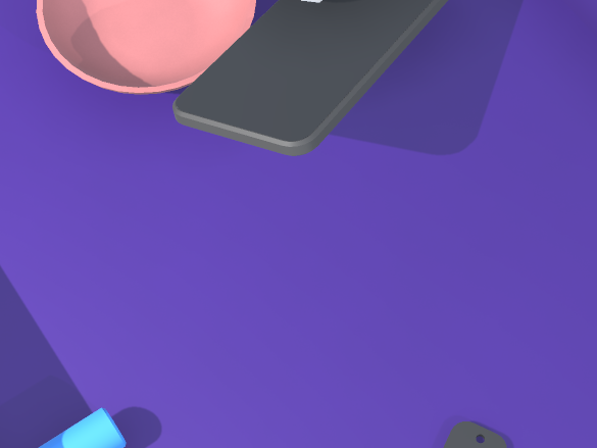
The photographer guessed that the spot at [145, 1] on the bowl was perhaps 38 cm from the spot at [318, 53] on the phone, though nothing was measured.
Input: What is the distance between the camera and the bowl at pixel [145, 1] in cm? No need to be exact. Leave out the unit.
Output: 67
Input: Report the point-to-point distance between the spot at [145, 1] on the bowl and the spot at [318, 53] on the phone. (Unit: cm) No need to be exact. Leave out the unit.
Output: 11
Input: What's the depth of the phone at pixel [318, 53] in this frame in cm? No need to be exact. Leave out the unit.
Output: 61
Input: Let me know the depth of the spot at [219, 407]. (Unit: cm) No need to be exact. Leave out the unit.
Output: 59
